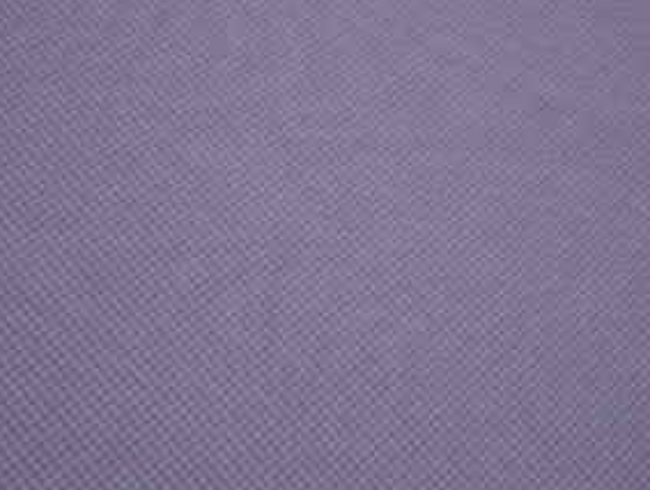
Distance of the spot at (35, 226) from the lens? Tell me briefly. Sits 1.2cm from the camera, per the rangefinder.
About 103.5cm, going by the photo. Is 1.2cm a typo?
